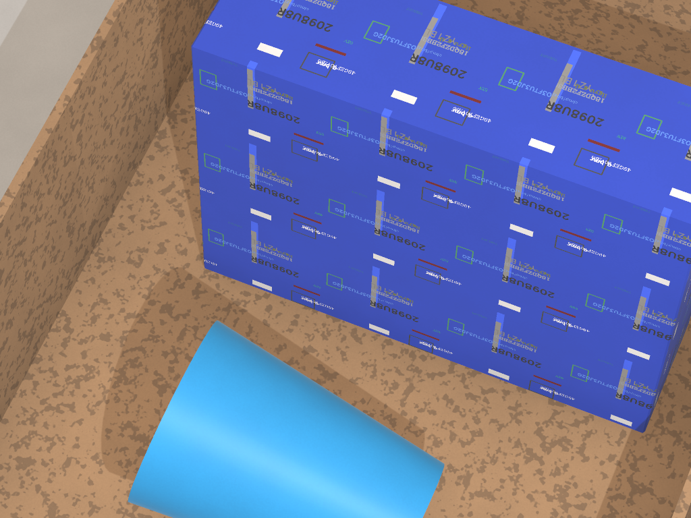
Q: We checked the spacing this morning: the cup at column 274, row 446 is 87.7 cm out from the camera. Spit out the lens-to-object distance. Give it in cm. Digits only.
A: 87.7
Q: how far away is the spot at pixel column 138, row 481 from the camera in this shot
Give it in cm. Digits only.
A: 88.4
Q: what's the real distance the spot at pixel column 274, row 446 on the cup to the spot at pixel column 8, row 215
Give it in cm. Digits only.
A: 14.5
